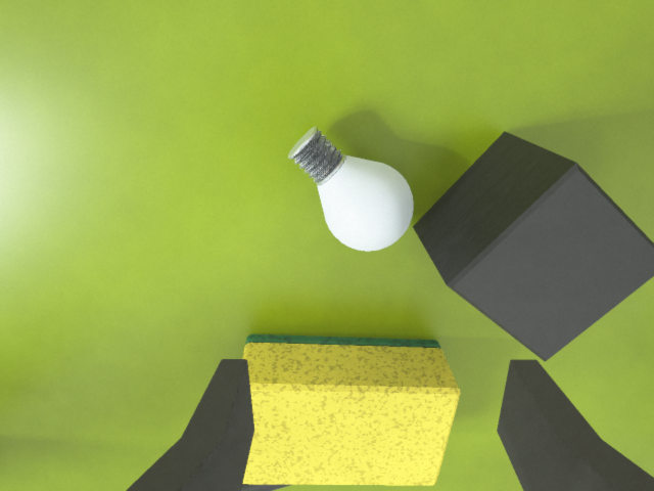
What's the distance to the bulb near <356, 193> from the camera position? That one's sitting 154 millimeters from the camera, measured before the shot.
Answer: The camera is 154 millimeters from the bulb near <356, 193>.
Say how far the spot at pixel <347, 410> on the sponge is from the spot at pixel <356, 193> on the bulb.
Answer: I get 101 millimeters.
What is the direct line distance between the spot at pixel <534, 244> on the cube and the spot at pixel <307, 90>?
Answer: I get 102 millimeters.
